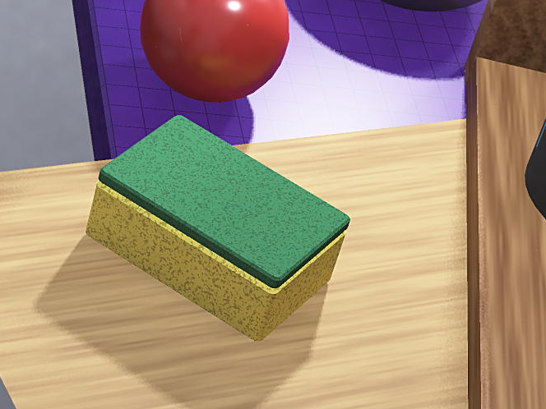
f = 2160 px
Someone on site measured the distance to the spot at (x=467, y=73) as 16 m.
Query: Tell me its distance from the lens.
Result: 16 m can't be right. It looks like about 1.037 m.
